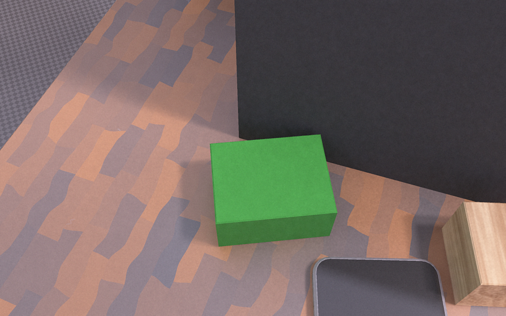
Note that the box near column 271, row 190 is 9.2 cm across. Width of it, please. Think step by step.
Actual span = 9.2 cm, as given
Answer: 9.2 cm
